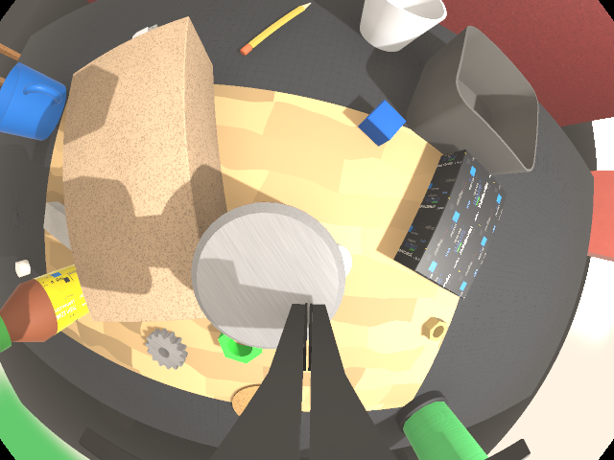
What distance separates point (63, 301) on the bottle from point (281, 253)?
Looks like 21.2 cm.
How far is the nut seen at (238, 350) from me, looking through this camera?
Estimated at 20.6 cm.
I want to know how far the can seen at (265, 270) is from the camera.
About 8.7 cm.
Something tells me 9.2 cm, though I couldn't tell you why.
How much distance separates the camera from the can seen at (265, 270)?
About 8.7 cm.
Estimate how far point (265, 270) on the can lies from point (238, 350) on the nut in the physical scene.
It comes to 16.8 cm.
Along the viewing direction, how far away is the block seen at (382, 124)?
About 17.9 cm.
